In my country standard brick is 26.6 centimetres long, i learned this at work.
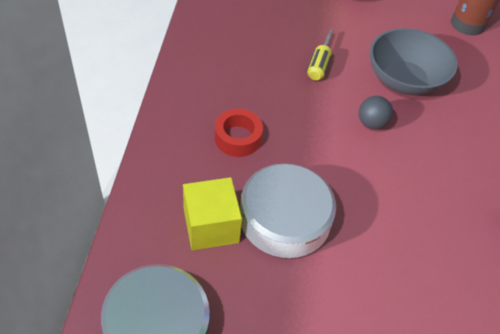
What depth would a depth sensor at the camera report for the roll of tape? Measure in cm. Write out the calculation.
True span ≈ 4.7 cm
Endpoints: (215, 131), (262, 134)
Span in the image = √((262 - 215)² + (134 - 131)²) = 47 px
Focal length ≈ 590 px
Depth = focal length × true span / span in the image = 590 × 4.7 / 47 = 59.0 cm
